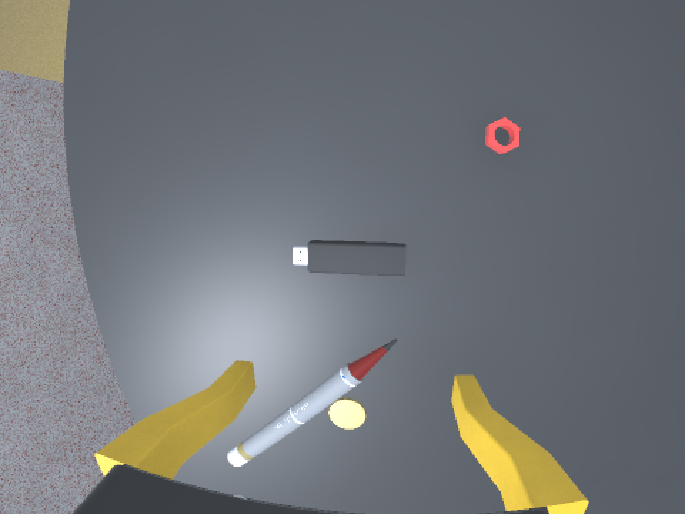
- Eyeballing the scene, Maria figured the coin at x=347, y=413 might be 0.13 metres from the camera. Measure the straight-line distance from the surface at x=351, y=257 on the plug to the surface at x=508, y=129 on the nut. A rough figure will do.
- The direct distance between the surface at x=351, y=257 on the plug and the surface at x=508, y=129 on the nut works out to 0.08 metres.
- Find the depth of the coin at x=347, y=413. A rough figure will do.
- Relative to the camera, the coin at x=347, y=413 sits at a depth of 0.17 metres.
